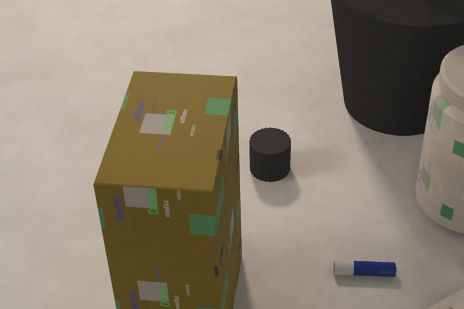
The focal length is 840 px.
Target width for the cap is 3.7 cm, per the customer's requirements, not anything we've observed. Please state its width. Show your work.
Distance from the camera ≈ 67.9 cm
Endpoints: (249, 154), (290, 154)
Size in the image = 290 − 249 = 41 px
True size = distance from the camera × size in the image ÷ focal length = 67.9 × 41 ÷ 840 = 3.3 cm
